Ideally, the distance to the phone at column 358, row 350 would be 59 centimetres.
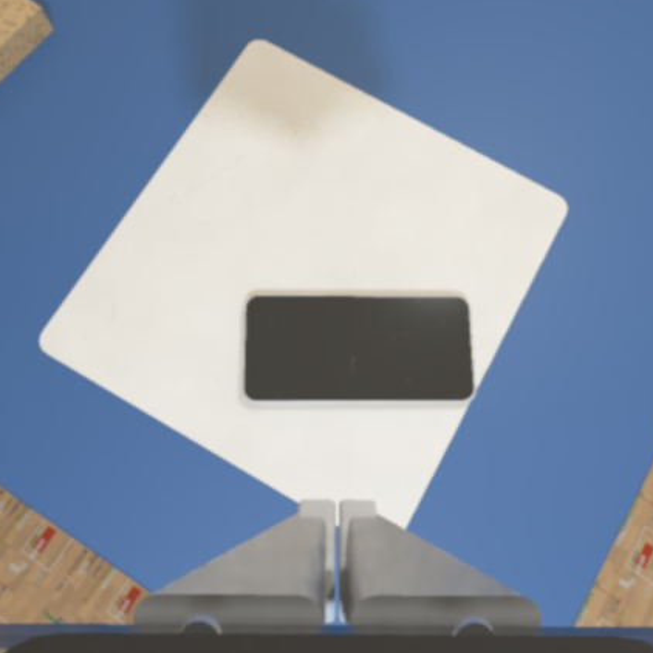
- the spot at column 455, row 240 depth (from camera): 44 centimetres
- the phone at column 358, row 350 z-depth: 41 centimetres
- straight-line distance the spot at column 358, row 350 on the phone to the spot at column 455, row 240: 11 centimetres
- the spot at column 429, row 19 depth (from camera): 48 centimetres
